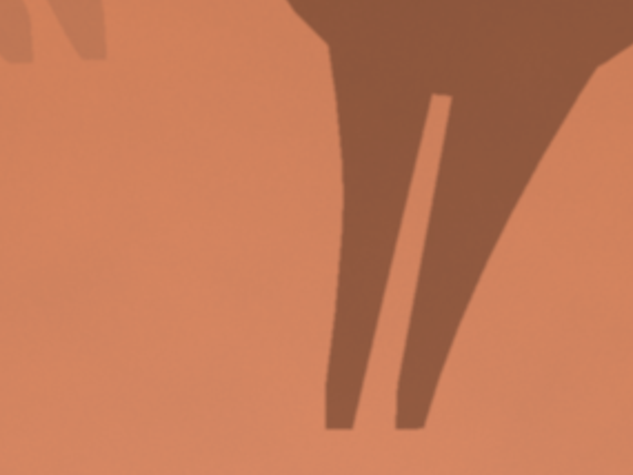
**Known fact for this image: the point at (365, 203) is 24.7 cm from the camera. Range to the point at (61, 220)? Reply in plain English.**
Along the camera's viewing axis, the point at (61, 220) is 24.8 cm out.

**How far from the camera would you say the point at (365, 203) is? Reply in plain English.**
Measured from the camera, the point at (365, 203) is 24.7 cm away.

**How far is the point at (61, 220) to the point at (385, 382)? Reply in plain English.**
The distance from the point at (61, 220) to the point at (385, 382) is 7.6 cm.

